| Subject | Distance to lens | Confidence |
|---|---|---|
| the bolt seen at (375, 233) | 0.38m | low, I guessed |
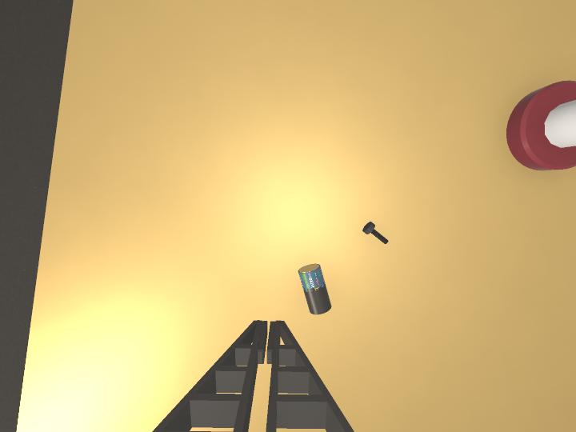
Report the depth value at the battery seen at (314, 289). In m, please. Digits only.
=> 0.277
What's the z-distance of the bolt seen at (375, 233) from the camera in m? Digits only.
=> 0.286
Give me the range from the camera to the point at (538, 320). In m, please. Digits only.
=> 0.308
